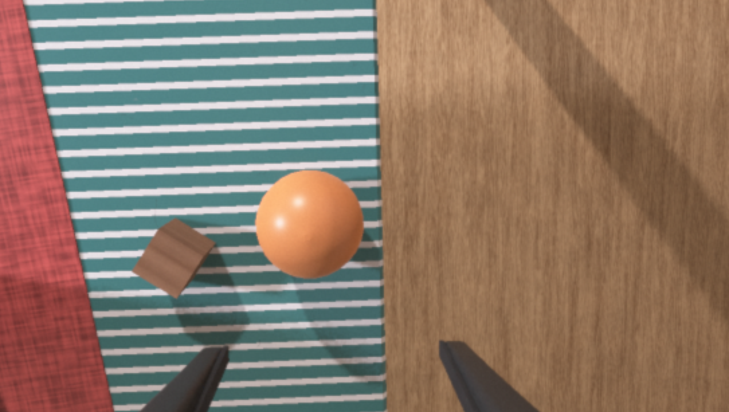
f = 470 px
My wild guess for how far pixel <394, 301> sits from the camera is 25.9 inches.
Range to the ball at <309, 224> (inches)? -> approximately 6.5 inches
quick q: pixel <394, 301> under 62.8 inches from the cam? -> yes
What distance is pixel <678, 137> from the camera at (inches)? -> approximately 39.6 inches
